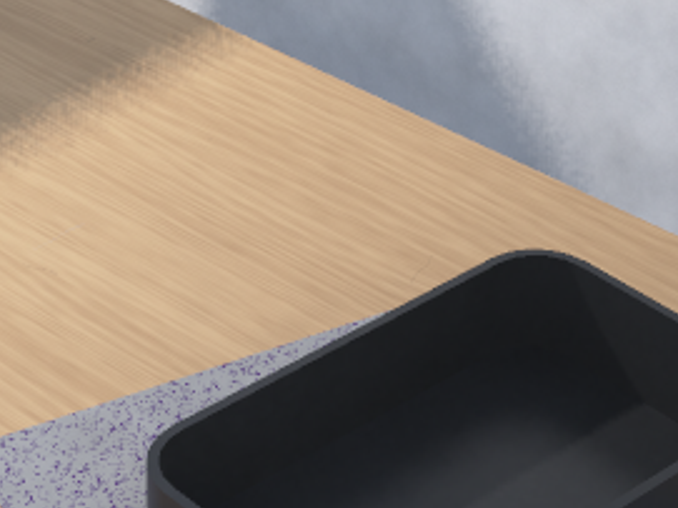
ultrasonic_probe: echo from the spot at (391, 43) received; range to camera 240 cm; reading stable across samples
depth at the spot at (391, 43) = 240 cm
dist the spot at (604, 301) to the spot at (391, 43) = 76.9 cm
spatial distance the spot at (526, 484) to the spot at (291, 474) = 15.9 cm
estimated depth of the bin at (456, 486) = 160.8 cm
